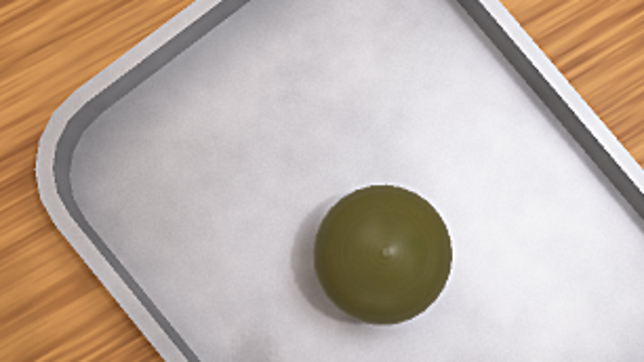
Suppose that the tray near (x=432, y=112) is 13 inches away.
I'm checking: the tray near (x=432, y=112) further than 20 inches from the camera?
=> No
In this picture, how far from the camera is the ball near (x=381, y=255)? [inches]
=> 11.1 inches
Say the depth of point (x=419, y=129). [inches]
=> 13 inches
